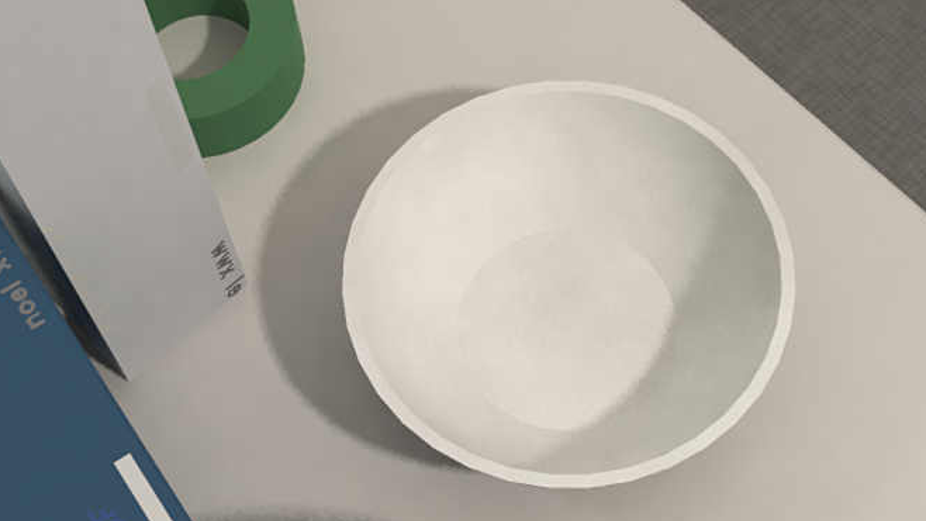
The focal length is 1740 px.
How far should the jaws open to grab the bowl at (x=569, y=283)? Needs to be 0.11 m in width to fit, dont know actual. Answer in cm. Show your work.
Depth ≈ 39.0 cm
Opposite edges: (342, 284), (794, 284)
Apparent span = 794 - 342 = 452 px
Actual span = depth · apparent span / focal length = 39.0 · 452 / 1740 = 10.1 cm
